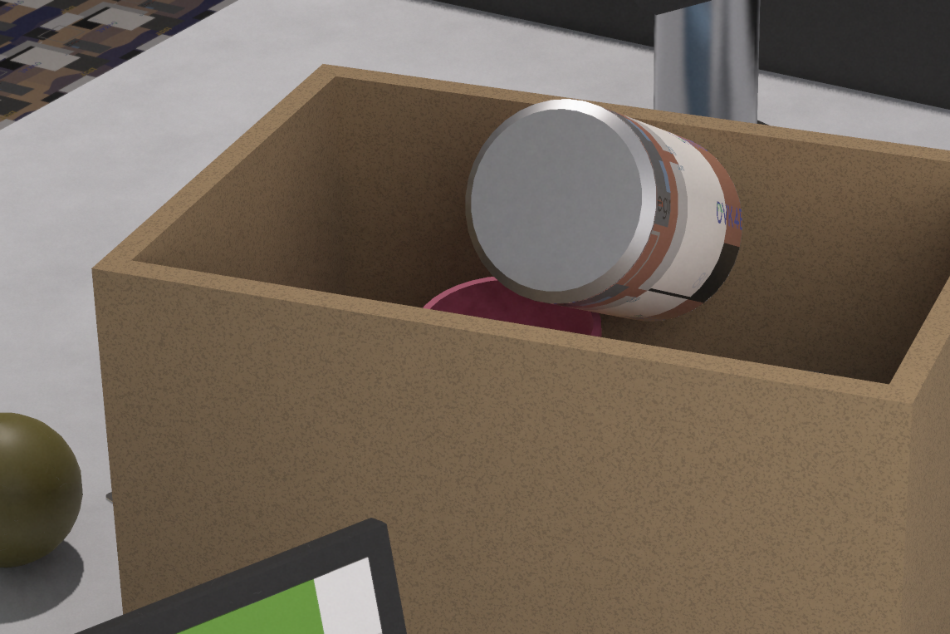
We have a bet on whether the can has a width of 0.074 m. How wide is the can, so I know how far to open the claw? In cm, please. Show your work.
Depth ≈ 107.0 cm
Edge pixels: (572, 307), (635, 120)
Size in the image = sqrt((635 - 572)^2 + (307 - 120)^2) = 197 px
Focal length ≈ 2980 px
Actual size = depth * size in the image / focal length = 107.0 * 197 / 2980 = 7.1 cm
